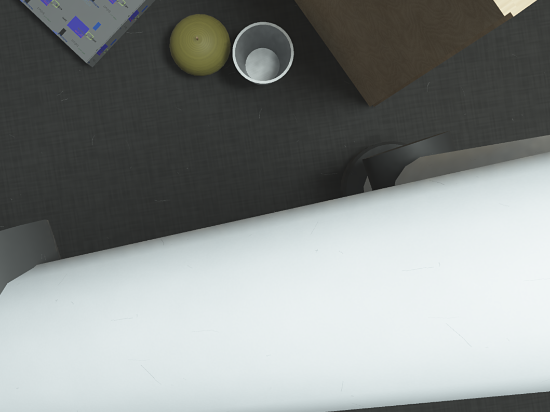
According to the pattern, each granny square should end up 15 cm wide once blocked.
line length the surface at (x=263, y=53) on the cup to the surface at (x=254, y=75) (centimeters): 3.2
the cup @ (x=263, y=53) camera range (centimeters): 89.6
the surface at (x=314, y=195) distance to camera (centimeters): 90.9
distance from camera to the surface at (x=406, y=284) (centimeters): 20
